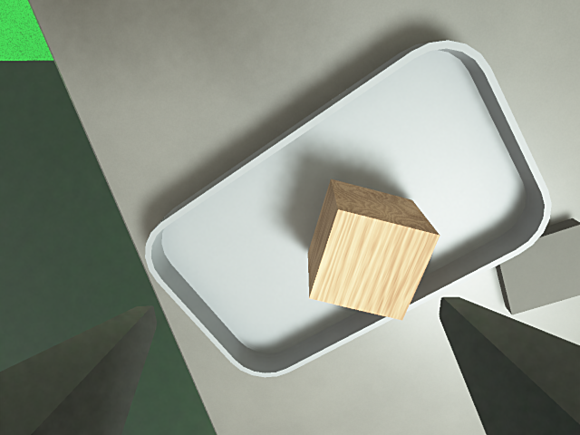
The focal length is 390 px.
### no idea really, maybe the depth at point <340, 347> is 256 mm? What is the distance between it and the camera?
approximately 285 mm

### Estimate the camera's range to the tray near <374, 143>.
approximately 226 mm

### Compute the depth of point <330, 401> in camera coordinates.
approximately 305 mm

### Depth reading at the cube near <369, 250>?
approximately 195 mm

